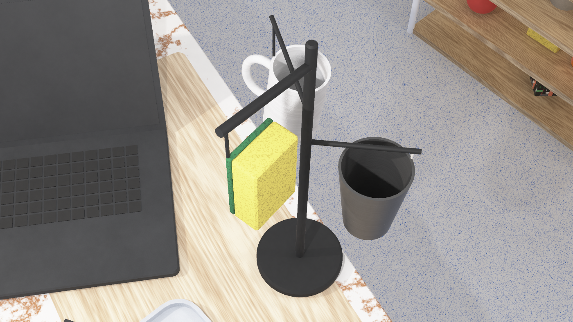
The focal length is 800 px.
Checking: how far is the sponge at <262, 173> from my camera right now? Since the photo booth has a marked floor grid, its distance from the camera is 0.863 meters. 0.863 meters
